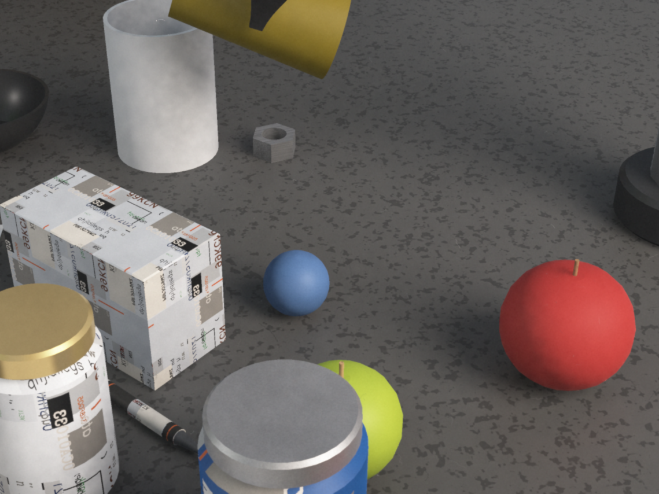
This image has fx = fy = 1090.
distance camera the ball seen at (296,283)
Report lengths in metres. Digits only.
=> 0.684
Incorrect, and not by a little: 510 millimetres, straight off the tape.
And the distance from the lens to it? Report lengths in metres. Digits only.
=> 0.51
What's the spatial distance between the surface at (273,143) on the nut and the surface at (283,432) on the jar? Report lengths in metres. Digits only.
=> 0.326
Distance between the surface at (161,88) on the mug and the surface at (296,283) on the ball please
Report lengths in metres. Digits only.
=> 0.167
